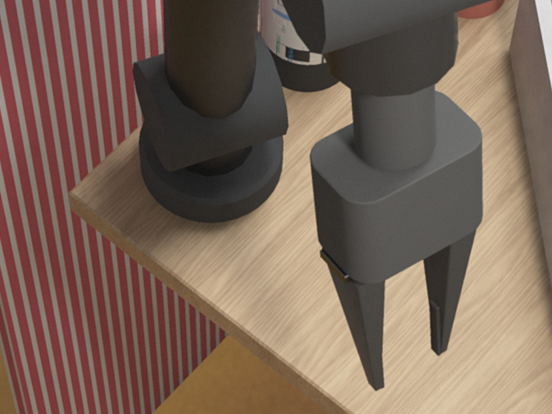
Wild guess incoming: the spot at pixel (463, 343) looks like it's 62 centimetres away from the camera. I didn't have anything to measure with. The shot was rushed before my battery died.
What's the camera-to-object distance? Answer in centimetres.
149.3 centimetres.
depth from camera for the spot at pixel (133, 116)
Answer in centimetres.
183.7 centimetres.
